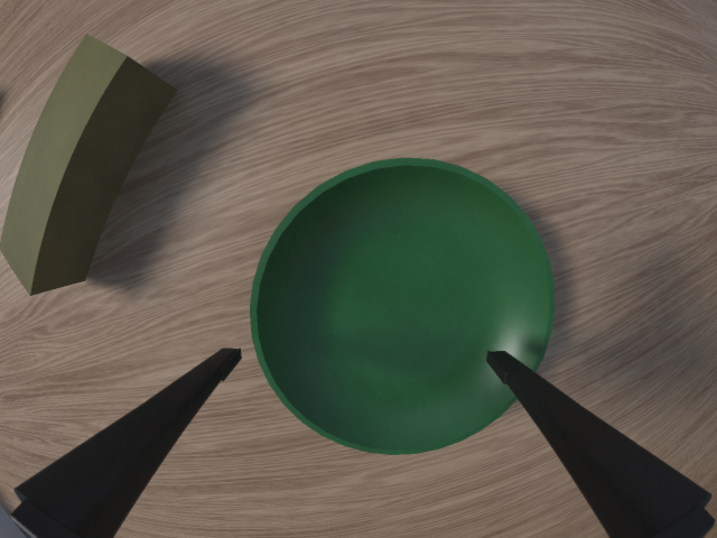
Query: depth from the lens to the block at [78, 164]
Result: Approximately 98 millimetres.
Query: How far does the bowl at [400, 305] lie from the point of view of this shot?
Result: Approximately 141 millimetres.
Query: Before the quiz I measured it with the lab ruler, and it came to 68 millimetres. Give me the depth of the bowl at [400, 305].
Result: 68 millimetres.
